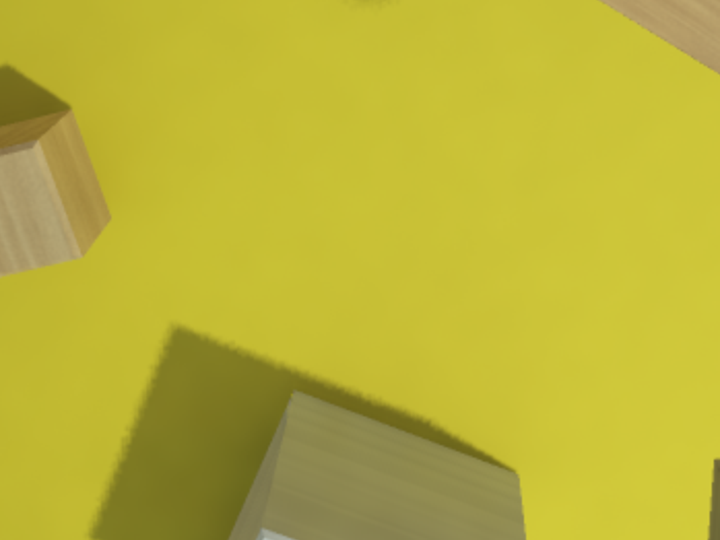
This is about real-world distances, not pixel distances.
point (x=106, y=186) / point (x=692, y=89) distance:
12.3 centimetres.
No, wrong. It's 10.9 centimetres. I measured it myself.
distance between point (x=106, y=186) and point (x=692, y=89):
10.9 centimetres.
